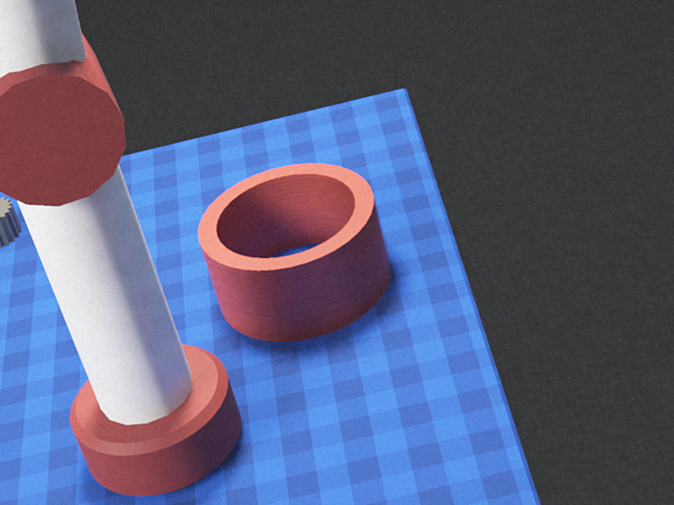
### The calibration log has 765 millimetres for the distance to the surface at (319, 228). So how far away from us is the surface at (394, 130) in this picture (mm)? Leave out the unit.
843

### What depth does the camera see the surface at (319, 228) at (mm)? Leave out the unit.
765

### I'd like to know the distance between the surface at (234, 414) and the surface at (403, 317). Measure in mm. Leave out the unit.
100

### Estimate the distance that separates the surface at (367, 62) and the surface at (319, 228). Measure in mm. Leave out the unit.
1604

